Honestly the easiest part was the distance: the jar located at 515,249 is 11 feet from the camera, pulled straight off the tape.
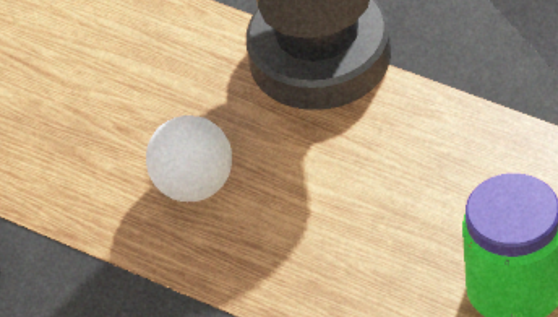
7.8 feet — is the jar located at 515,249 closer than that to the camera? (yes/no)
No

